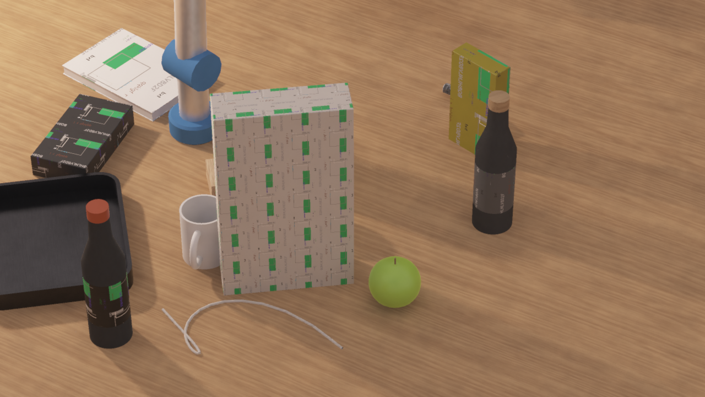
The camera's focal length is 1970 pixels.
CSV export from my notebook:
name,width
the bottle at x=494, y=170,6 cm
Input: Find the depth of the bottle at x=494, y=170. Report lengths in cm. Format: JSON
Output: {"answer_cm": 289}
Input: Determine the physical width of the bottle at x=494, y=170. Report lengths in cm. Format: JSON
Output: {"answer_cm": 6}
